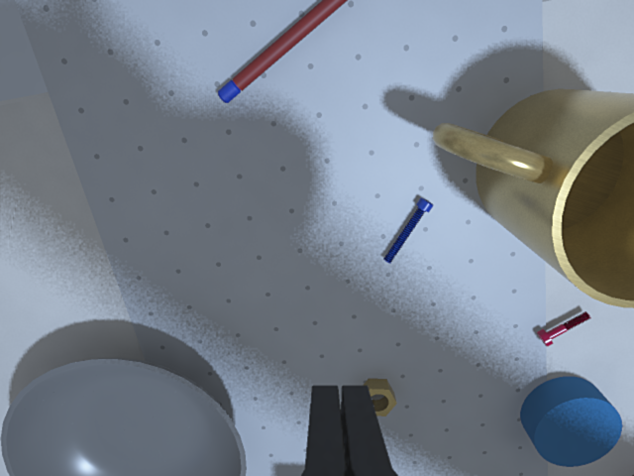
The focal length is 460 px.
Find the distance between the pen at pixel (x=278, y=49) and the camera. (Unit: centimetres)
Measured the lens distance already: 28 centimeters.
28
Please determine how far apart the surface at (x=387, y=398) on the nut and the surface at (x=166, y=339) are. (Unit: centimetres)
18
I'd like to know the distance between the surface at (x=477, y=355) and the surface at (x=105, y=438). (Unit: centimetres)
31.7
